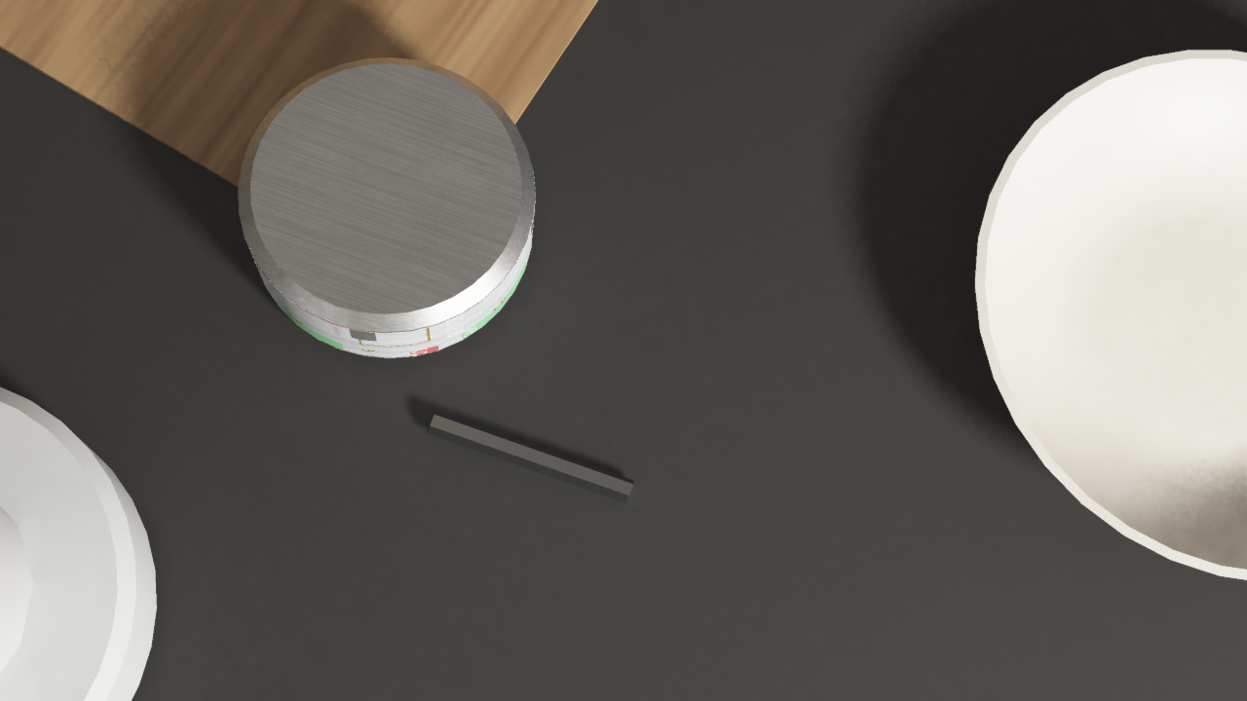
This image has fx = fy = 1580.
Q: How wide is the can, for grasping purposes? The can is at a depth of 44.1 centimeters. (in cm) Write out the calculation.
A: Depth ~ 44.1 cm (your figure)
Edge pixels: (239, 207), (534, 207)
Apparent size = 534 - 239 = 295 px
True size = depth * apparent size / focal length = 44.1 * 295 / 1580 = 8.2 cm
